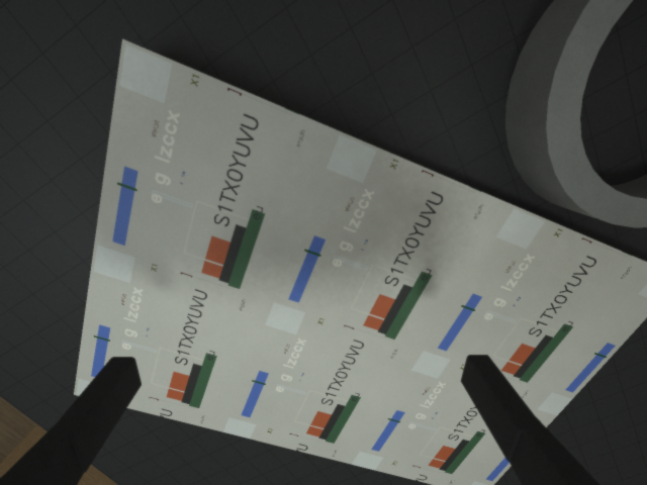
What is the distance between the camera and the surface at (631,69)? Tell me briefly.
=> Maybe 0.118 metres.
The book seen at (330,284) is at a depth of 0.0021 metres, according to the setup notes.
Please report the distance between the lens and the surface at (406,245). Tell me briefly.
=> Somewhere near 0.127 metres.
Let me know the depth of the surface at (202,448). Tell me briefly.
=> It's roughly 0.191 metres from the lens.
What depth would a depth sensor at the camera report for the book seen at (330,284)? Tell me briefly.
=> About 0.133 metres, going by the photo. Is 0.0021 metres a typo?
